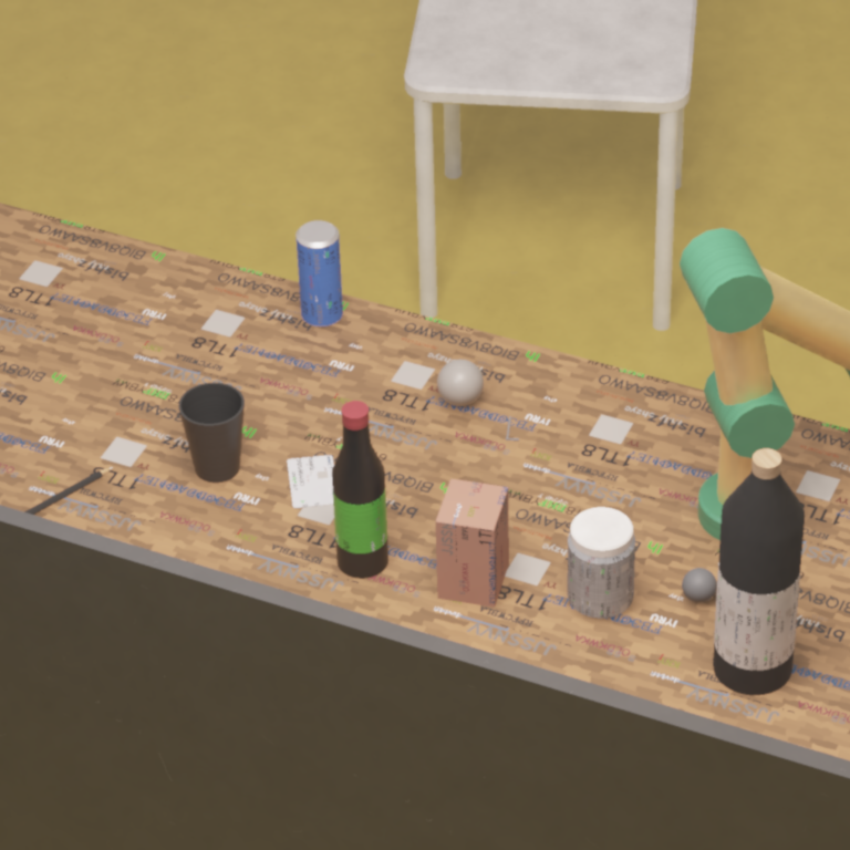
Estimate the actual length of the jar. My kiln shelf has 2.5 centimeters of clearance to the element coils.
12 centimeters.
